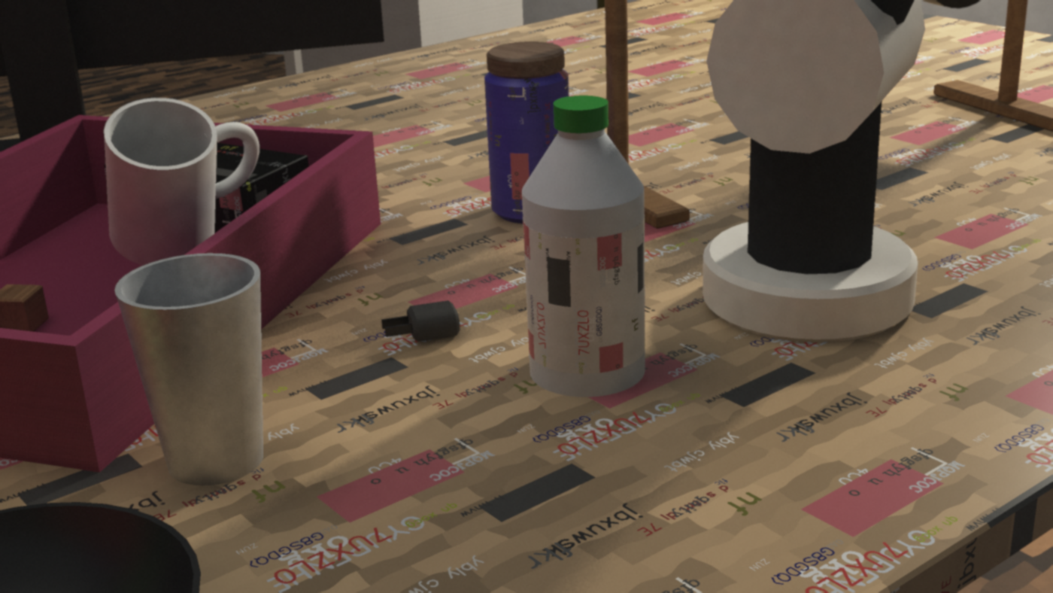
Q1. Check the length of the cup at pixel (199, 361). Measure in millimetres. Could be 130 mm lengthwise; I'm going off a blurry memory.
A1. 120

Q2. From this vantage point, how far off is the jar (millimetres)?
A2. 995

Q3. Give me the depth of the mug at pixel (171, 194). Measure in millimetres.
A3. 843

